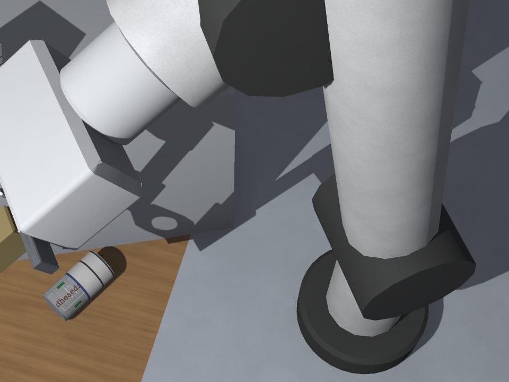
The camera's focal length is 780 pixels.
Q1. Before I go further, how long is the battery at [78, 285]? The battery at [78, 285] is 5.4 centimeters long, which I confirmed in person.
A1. 5.4 centimeters

